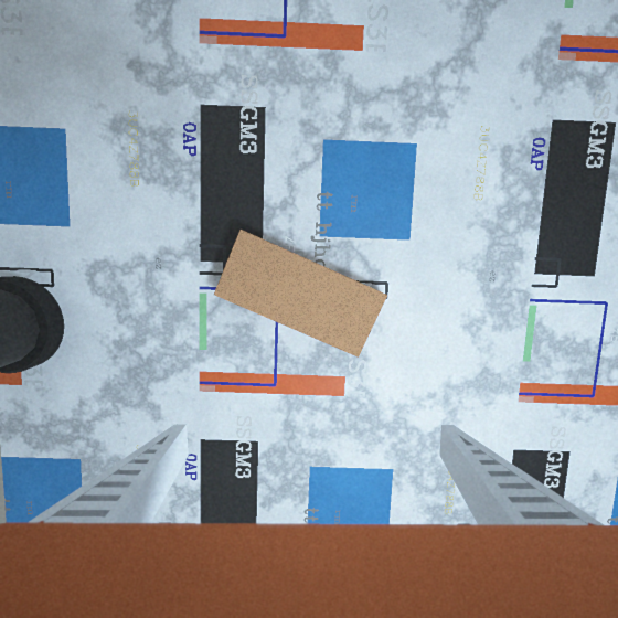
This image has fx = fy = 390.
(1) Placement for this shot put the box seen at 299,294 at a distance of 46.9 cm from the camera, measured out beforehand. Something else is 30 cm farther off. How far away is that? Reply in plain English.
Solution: That comes to 76.9 cm.
